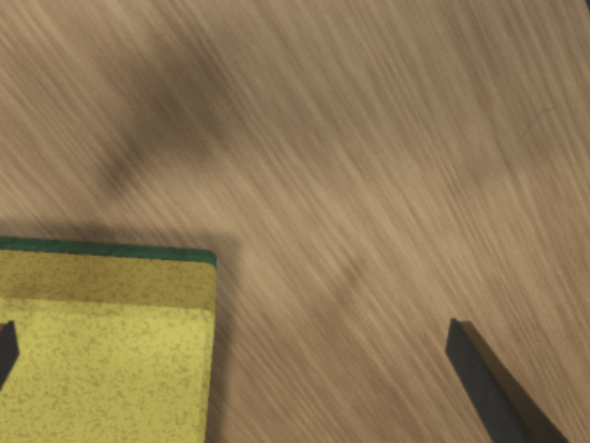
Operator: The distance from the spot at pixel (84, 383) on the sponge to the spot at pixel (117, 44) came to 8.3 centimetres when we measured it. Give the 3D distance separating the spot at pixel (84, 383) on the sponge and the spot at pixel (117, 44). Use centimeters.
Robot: 8.3 centimetres
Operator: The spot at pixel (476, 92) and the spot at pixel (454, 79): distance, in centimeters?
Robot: around 0.7 centimetres
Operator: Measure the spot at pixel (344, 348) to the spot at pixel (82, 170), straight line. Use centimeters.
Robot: around 9.5 centimetres
